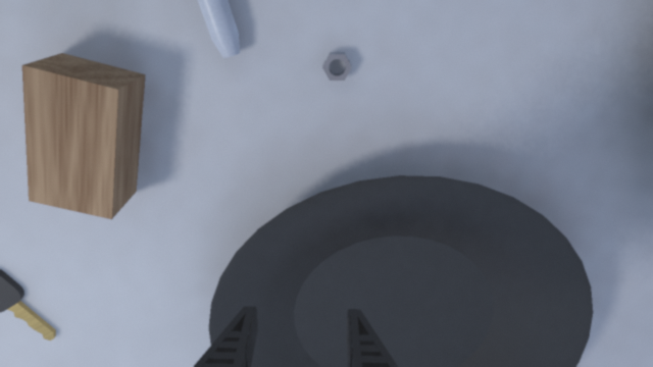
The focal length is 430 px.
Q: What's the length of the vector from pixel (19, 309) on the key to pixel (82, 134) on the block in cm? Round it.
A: 12 centimeters
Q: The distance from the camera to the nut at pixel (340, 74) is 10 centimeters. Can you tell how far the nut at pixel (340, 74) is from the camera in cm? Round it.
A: 10 centimeters
